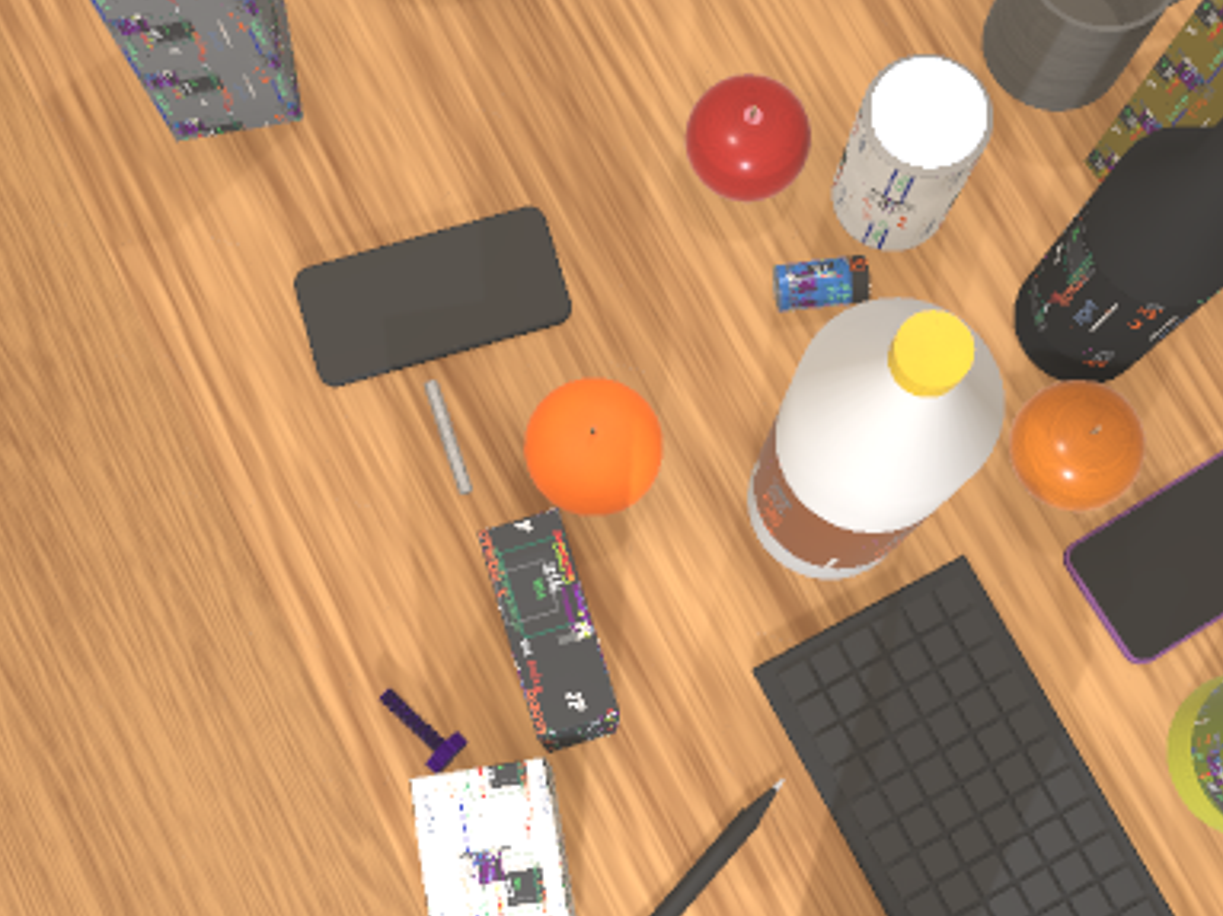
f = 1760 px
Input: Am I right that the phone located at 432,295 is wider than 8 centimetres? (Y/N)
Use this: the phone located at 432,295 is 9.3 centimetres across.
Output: Y
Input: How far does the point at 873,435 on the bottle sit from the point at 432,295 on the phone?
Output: 46 centimetres
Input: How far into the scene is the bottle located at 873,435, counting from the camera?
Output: 91.6 centimetres
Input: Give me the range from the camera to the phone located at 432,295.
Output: 127.7 centimetres
